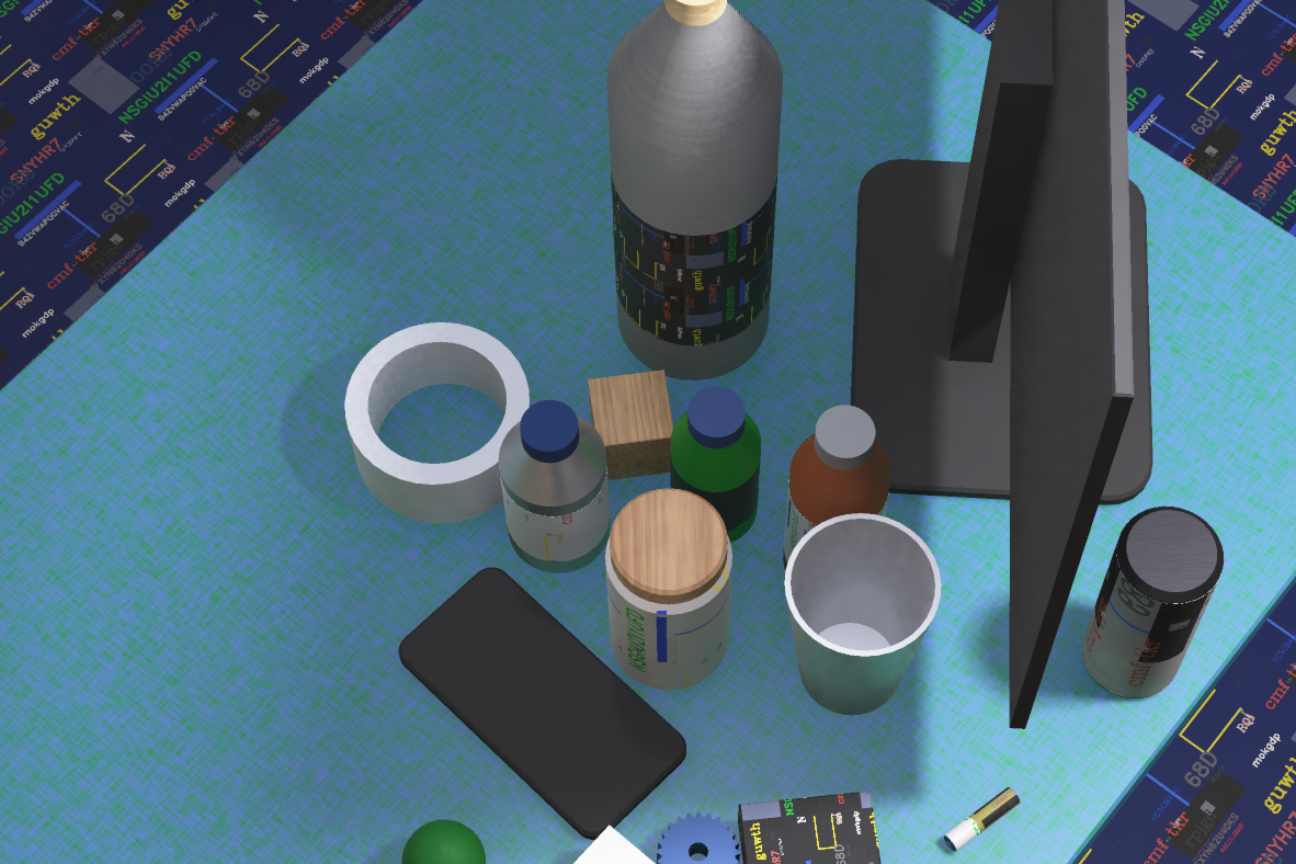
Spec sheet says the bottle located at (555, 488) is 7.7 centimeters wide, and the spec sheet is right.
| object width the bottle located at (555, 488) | 7.7 centimeters. |
